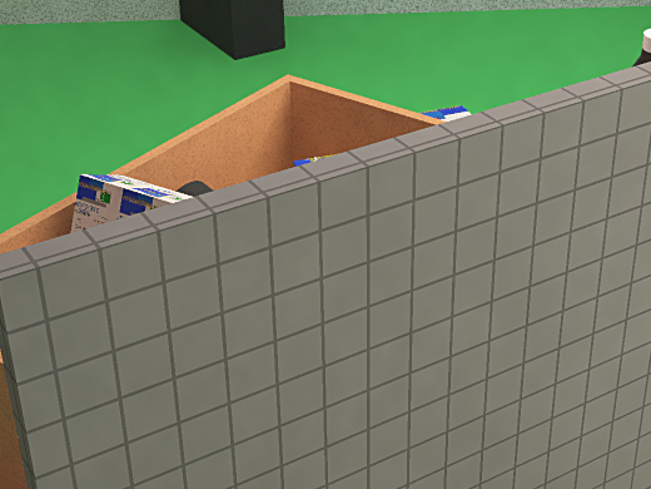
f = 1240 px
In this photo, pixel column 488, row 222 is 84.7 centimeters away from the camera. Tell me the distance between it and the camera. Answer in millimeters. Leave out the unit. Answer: 847
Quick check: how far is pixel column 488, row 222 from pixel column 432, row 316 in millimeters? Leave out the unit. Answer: 77
